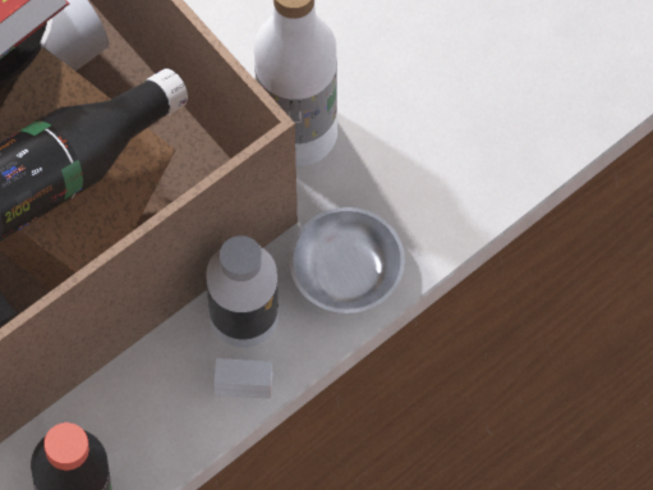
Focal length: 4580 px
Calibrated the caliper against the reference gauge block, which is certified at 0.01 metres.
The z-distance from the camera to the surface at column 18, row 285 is 3.37 metres.
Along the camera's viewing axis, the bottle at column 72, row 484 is 3.2 metres out.
